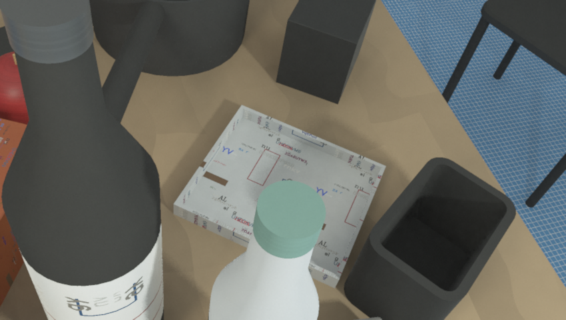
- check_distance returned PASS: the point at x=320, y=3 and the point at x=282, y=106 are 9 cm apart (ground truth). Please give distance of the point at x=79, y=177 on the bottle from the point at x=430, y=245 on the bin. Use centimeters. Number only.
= 29.3
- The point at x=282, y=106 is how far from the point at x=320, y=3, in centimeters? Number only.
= 9
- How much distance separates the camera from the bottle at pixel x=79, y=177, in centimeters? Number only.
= 21.5
